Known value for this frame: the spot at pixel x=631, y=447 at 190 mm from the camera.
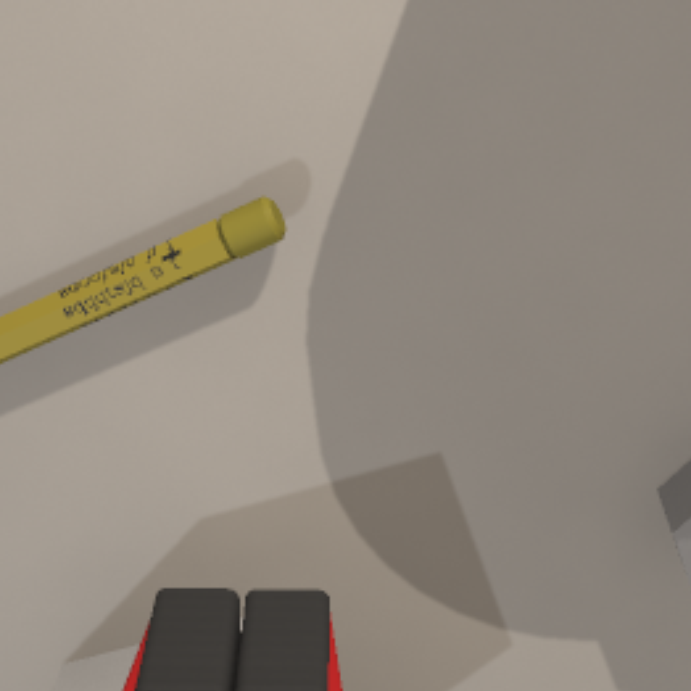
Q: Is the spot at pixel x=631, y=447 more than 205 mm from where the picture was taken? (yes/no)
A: No
